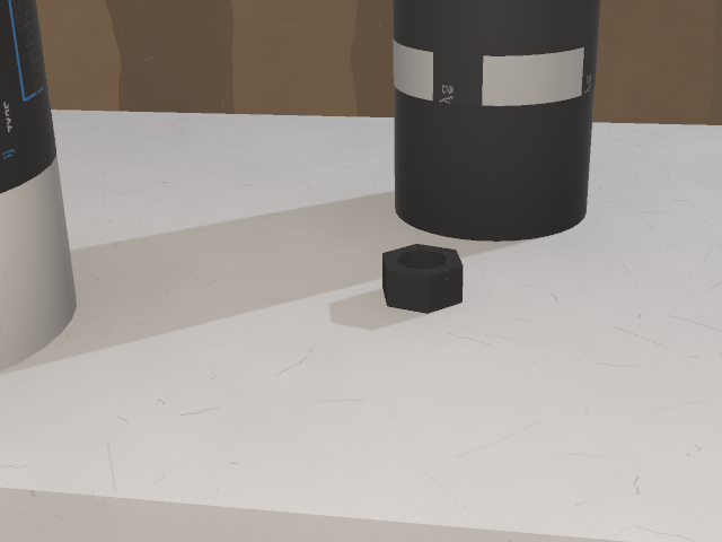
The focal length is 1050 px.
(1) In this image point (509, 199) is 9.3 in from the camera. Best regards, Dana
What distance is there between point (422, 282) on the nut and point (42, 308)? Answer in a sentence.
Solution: It comes to 2.8 in.
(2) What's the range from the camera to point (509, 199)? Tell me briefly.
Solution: 9.3 in, going by the figure you gave.
